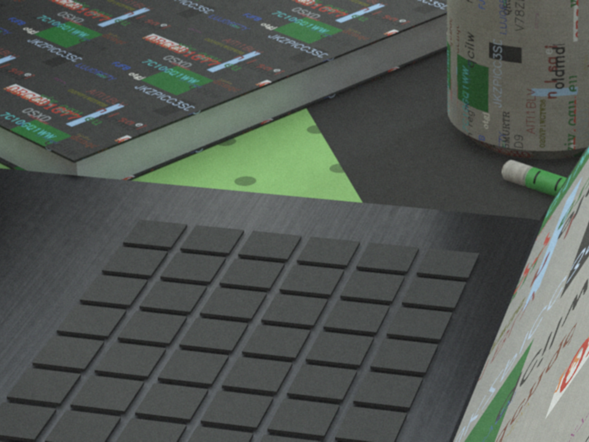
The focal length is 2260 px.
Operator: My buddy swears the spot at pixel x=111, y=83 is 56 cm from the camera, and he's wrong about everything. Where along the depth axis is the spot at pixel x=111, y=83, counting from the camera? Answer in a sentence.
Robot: Its depth is about 81.6 cm.
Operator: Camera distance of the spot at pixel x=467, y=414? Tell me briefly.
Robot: 59 cm, roughly.
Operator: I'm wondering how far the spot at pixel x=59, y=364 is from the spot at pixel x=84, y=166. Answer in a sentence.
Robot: It comes to 13.5 cm.
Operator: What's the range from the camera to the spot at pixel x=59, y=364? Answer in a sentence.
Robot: I'd estimate 64.5 cm.
